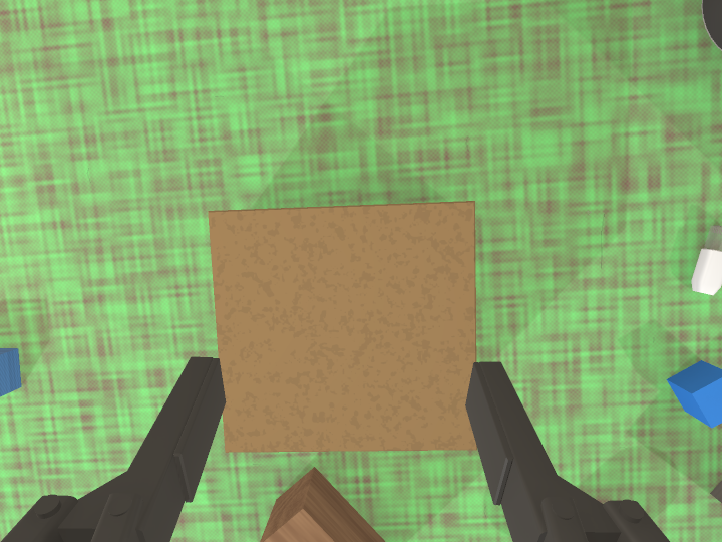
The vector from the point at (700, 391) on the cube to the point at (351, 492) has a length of 233 mm.
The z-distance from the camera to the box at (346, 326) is 236 mm.
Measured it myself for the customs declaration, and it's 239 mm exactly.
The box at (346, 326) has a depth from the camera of 239 mm.
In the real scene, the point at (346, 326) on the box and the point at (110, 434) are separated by 215 mm, point to point.
